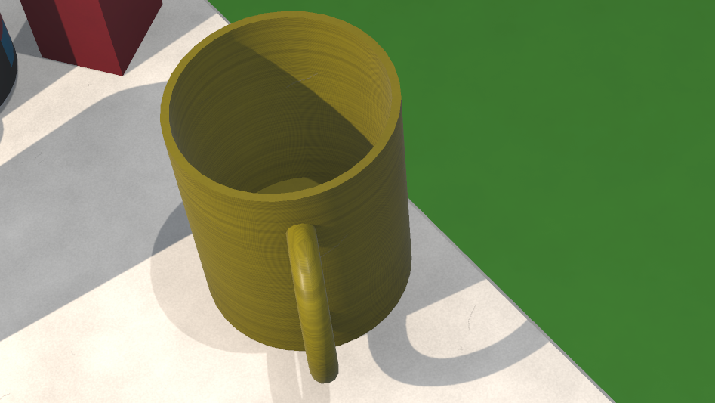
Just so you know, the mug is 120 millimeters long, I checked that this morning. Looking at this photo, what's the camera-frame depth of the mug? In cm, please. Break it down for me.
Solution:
Physical size = 12.0 cm (from the question)
Edge pixels: (253, 16), (351, 340)
Size in pixels = √((351 - 253)² + (340 - 16)²) = 338 px
Focal length ≈ 1380 px
Depth = focal length × physical size / size in pixels = 1380 × 12.0 / 338 = 49.0 cm
